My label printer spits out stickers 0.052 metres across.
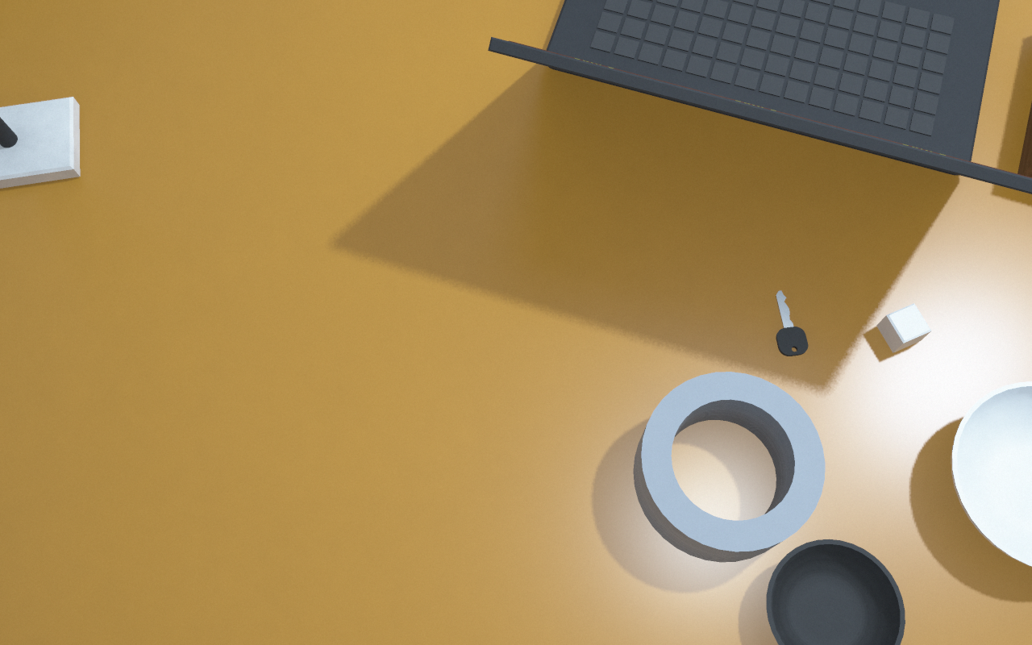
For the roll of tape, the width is 0.119 metres.
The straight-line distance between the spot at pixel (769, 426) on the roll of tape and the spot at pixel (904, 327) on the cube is 0.123 metres.
